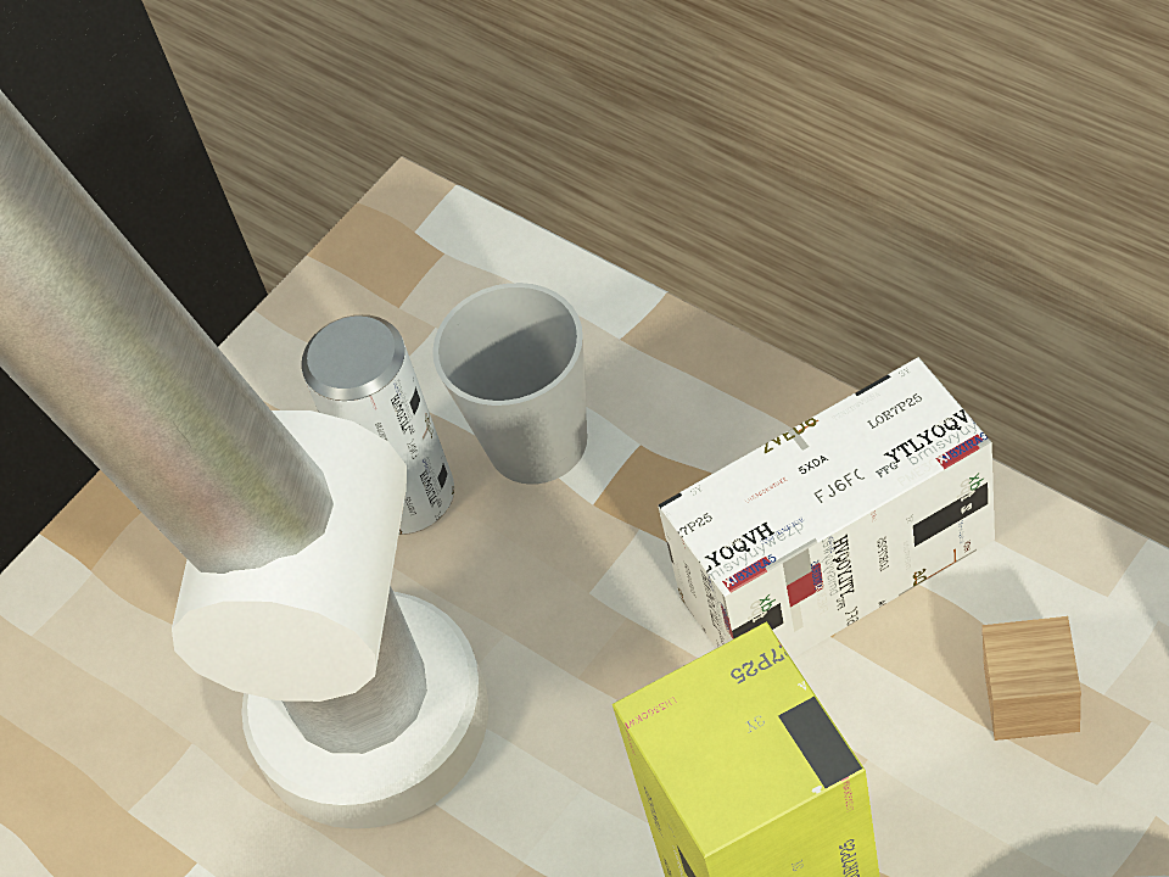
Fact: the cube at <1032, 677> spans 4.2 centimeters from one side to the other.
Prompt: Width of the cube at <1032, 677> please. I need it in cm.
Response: 4.2 cm

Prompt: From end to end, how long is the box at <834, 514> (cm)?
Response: 17.3 cm

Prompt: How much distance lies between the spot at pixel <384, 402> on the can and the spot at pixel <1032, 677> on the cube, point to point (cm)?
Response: 34.1 cm

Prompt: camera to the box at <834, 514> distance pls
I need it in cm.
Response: 114.9 cm

